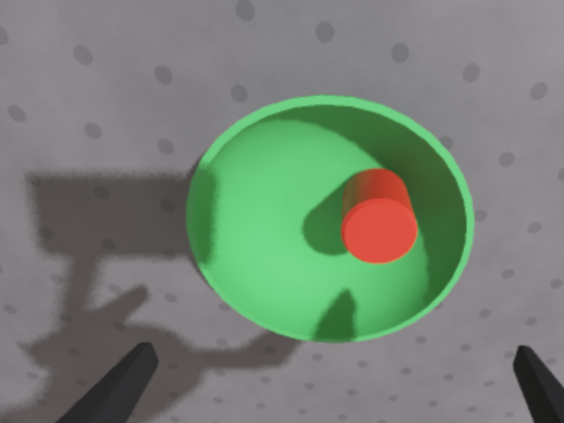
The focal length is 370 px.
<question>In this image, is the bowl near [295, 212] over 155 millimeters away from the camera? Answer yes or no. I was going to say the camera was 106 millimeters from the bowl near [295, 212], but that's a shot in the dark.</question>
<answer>Yes</answer>
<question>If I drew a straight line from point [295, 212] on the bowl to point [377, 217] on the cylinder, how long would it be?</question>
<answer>58 millimeters</answer>
